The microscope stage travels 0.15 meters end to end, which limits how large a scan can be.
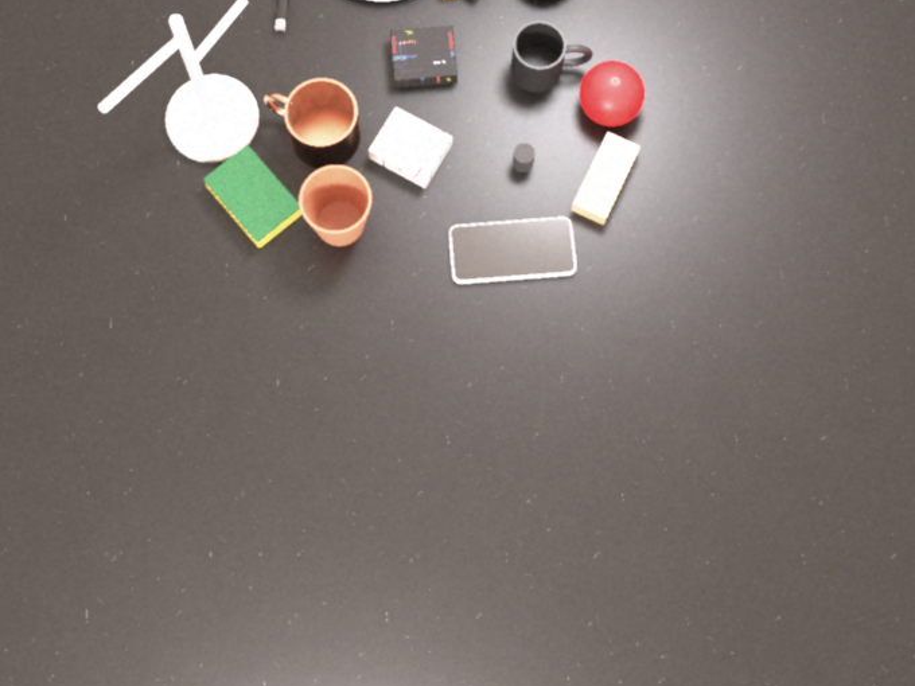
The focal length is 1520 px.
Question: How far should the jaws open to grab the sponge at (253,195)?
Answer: roughly 0.07 meters

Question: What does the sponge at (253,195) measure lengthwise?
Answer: 0.11 meters or so.

